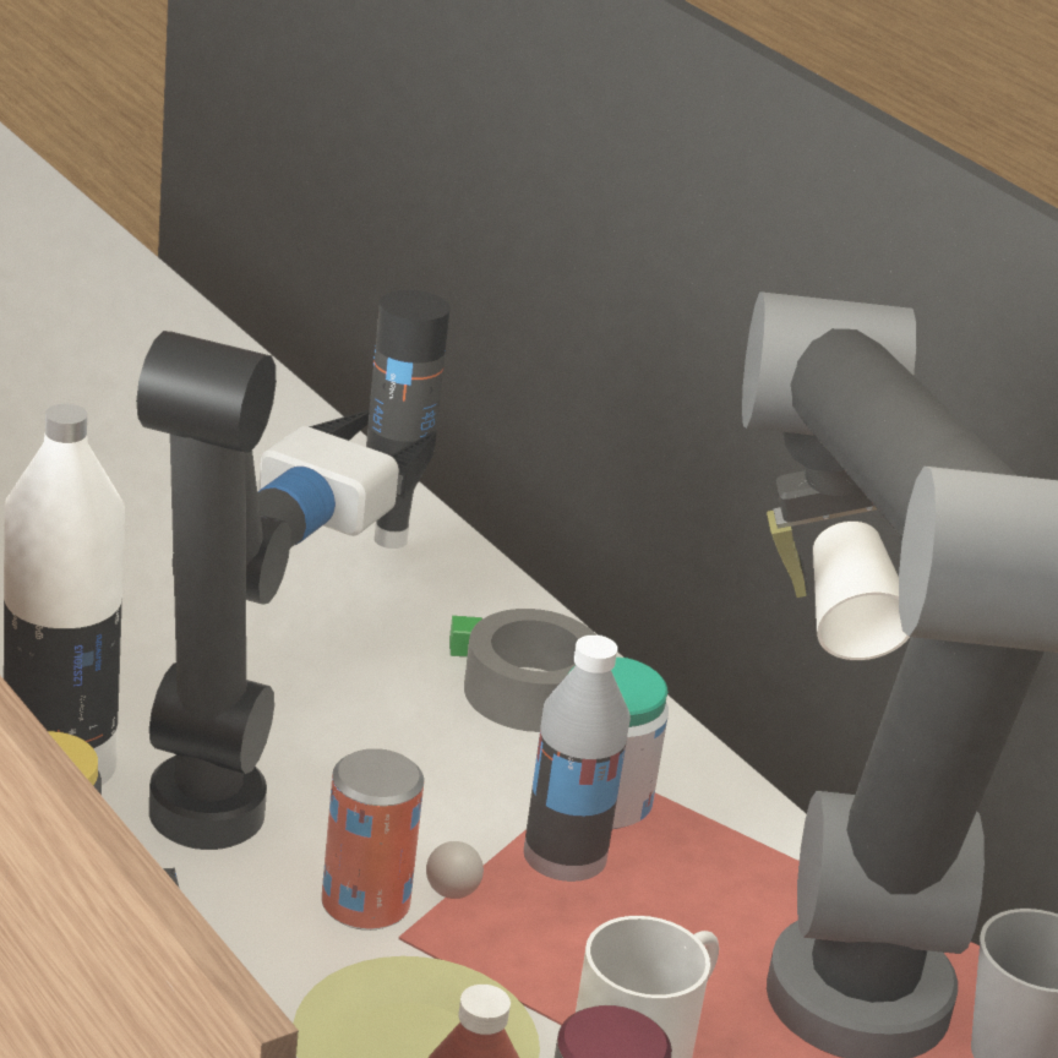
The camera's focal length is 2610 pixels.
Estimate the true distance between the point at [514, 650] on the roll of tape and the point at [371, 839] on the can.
~39 centimeters

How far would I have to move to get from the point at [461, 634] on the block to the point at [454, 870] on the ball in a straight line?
~34 centimeters

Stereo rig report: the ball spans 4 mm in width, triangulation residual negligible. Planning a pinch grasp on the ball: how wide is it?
About 4 centimeters, going by the photo. Is 4 mm a typo?

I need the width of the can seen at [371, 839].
~6 centimeters

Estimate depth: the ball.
~192 centimeters

